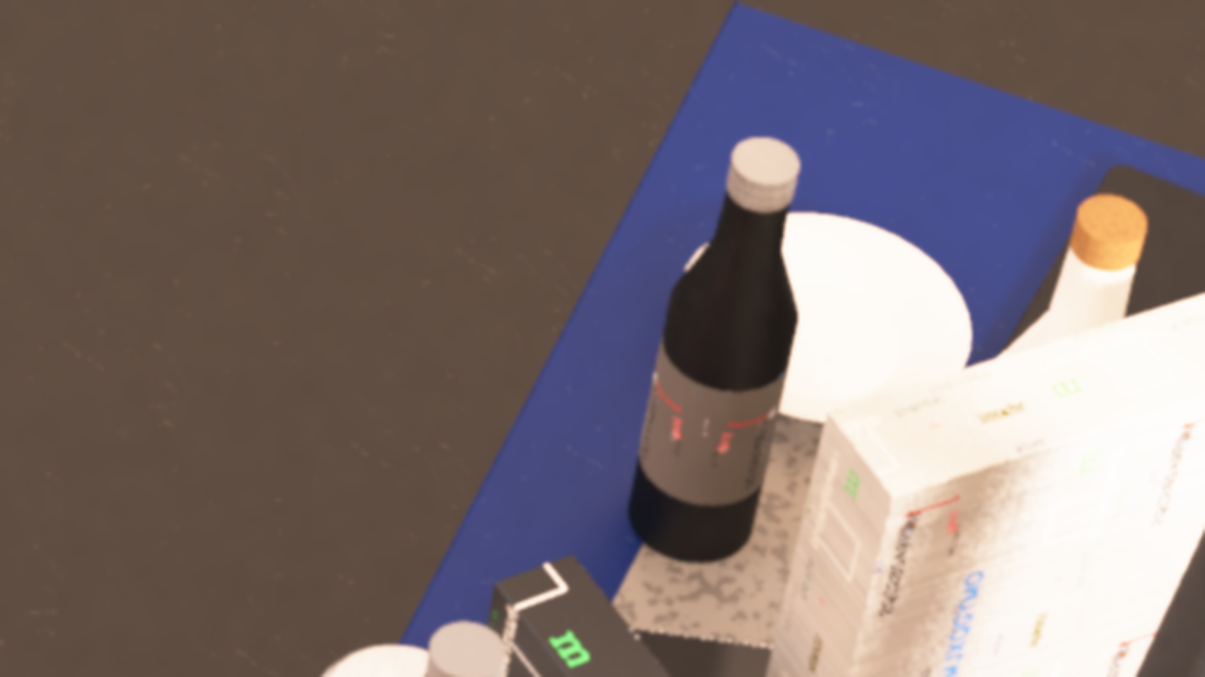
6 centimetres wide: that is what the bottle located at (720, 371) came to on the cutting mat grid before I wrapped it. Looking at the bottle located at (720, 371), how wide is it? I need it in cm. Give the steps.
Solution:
Real size ~ 6.0 cm (given)
So the width is 6.0 cm.
